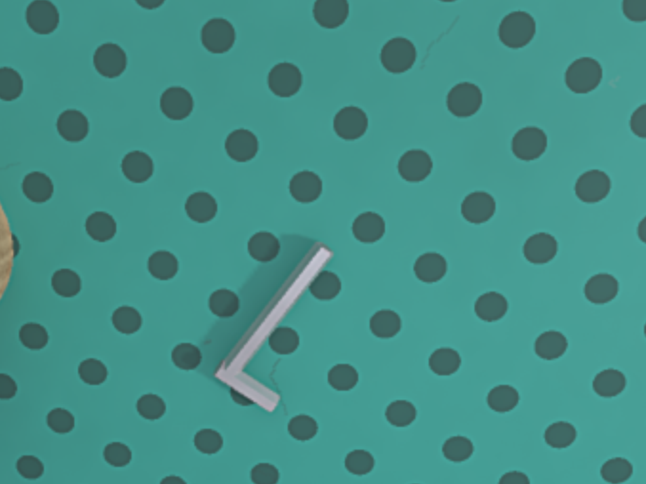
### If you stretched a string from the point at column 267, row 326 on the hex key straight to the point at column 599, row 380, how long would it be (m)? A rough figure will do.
0.09 metres or so.

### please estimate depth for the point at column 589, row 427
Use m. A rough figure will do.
It's 0.21 metres away.

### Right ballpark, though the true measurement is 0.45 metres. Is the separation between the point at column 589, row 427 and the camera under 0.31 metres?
no

